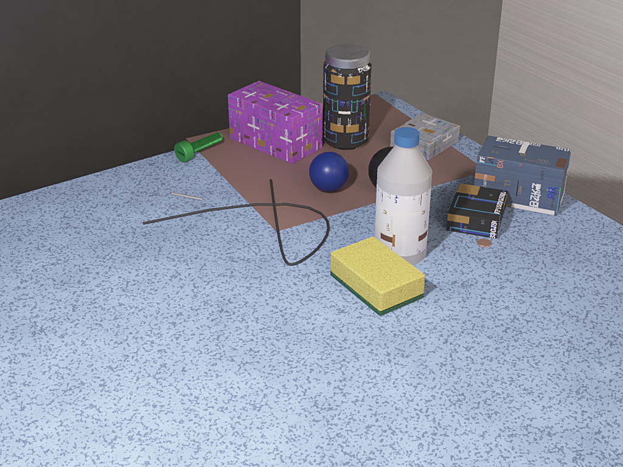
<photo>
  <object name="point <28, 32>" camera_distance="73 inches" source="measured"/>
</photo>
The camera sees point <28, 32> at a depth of 73 inches.
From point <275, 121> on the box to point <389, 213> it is 15 inches.
